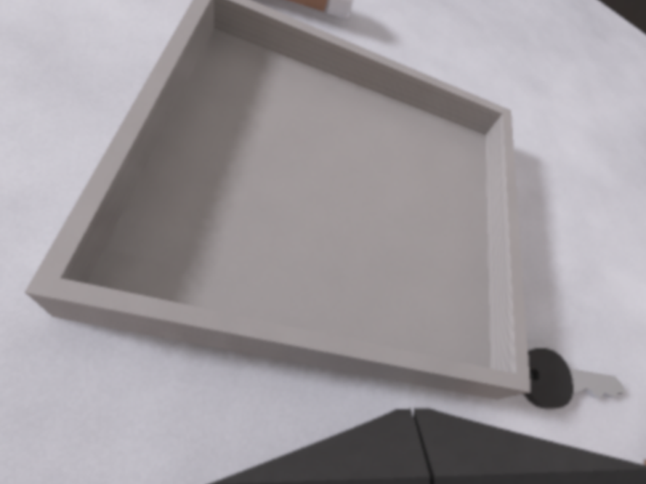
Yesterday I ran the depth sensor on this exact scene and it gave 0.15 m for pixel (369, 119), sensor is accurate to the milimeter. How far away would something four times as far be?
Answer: 0.6 m
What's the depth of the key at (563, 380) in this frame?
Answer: Roughly 0.114 m
